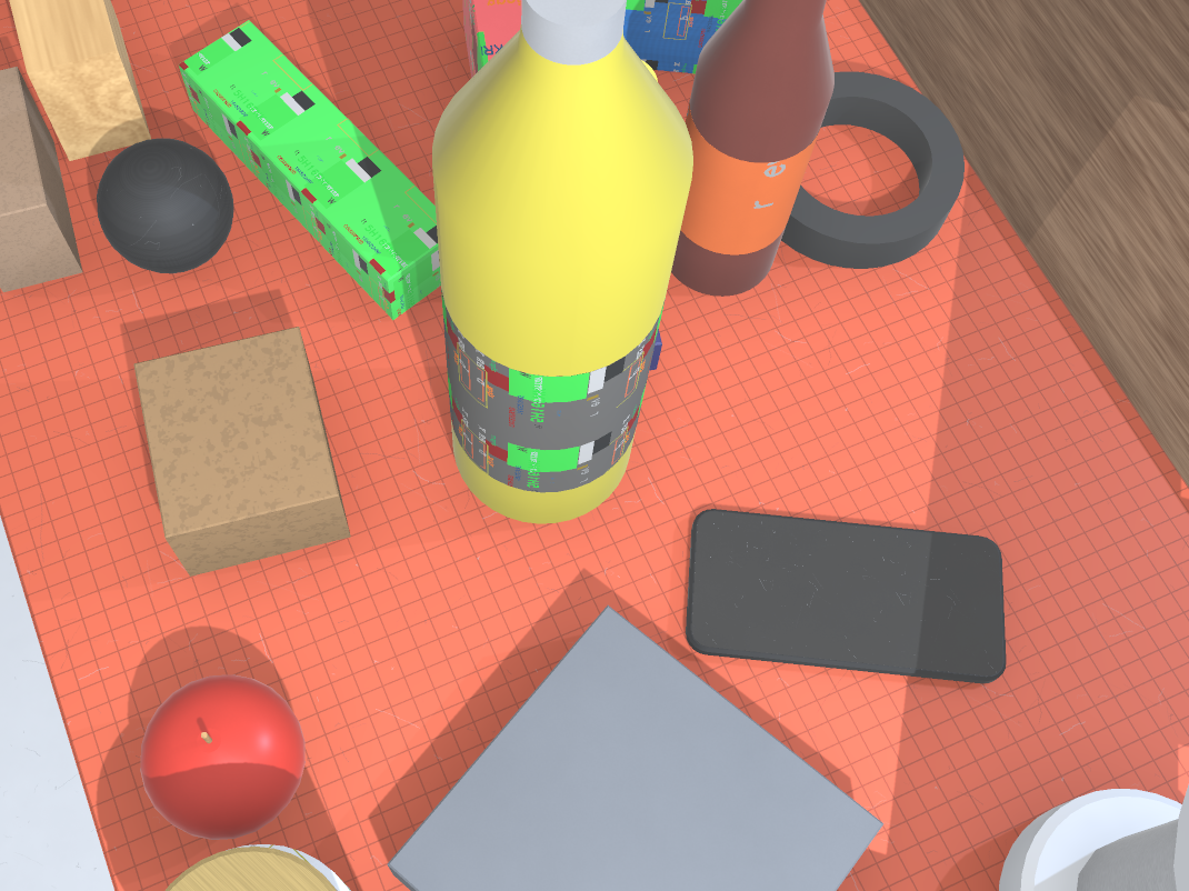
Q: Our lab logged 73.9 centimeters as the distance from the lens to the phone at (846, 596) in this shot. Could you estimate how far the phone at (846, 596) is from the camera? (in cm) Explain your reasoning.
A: Distance from the camera = 73.9 cm (your figure)
Answer: 73.9 cm
